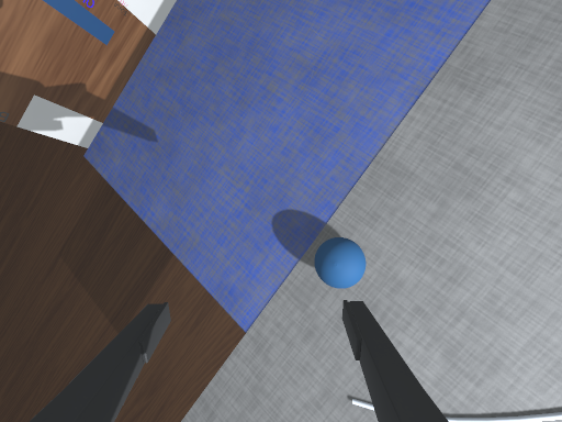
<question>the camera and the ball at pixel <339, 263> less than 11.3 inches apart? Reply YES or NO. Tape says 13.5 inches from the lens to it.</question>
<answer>NO</answer>
